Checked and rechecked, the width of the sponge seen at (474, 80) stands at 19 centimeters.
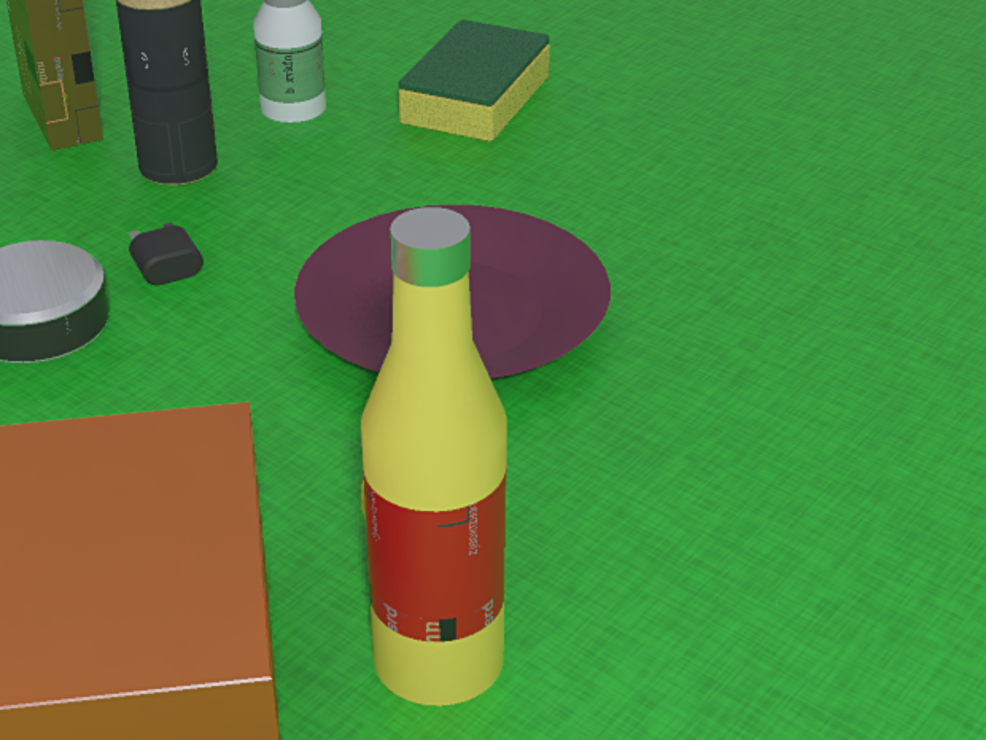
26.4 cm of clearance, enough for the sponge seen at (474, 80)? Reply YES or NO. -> YES
